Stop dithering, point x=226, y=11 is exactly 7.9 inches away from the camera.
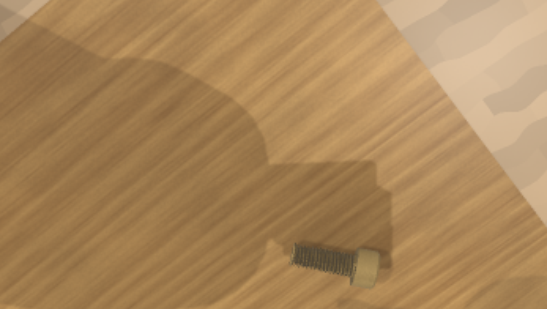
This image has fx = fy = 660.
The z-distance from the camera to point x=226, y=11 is 7.9 inches.
